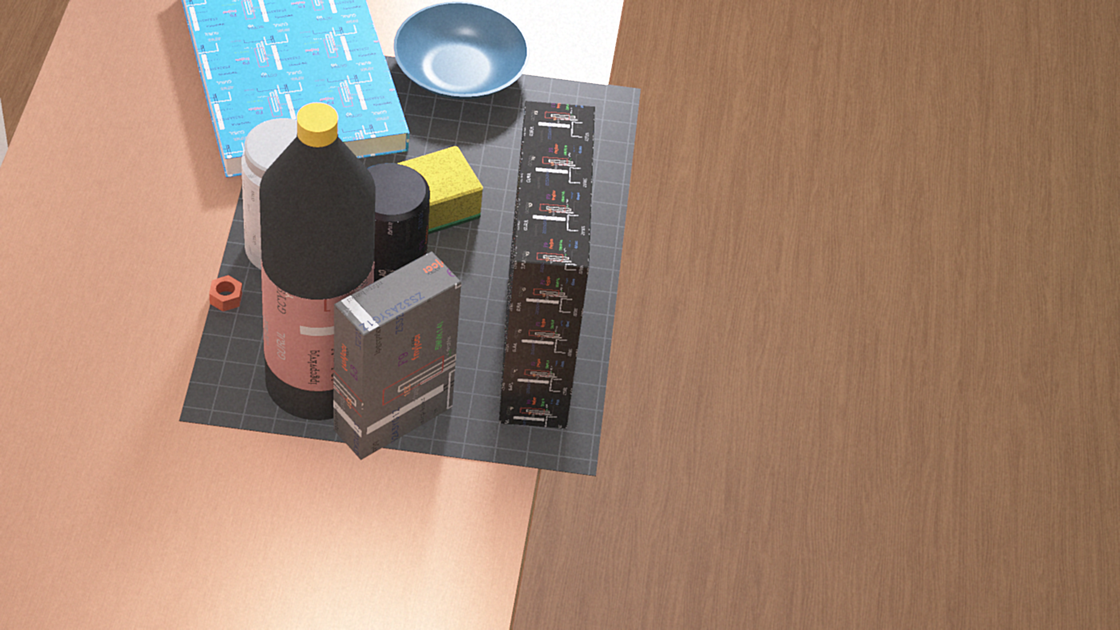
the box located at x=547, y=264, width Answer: around 0.06 metres
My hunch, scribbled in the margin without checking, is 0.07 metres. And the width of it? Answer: around 0.06 metres
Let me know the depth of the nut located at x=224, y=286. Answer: around 1.94 metres
